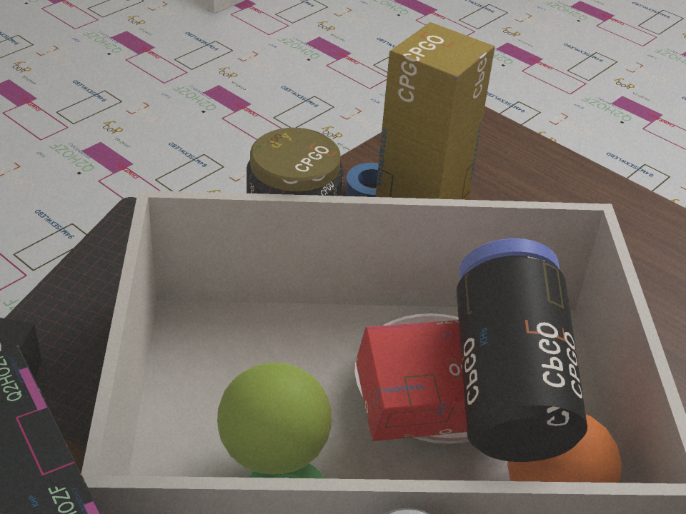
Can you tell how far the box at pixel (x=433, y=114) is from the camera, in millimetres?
921mm
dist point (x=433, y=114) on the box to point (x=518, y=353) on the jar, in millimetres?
304mm
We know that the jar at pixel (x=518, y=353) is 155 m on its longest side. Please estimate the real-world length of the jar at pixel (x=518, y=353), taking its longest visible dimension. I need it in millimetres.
About 155mm, going by the photo. Is 155 m a typo?
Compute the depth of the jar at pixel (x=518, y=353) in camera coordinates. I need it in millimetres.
685mm
